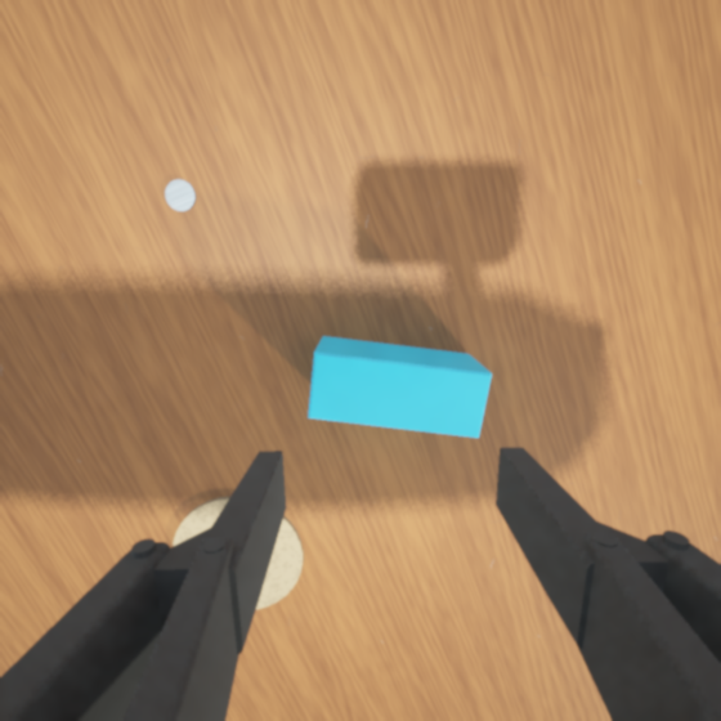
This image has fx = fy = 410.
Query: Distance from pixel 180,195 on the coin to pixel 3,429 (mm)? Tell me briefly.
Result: Straight line: 211 mm.
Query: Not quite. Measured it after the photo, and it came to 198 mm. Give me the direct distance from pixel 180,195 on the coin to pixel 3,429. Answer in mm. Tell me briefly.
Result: That's given as 198 mm.
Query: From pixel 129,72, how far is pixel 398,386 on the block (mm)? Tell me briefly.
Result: 224 mm
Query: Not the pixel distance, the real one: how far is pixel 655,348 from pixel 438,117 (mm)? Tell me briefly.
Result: 193 mm
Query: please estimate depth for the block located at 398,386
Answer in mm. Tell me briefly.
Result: Depth: 211 mm.
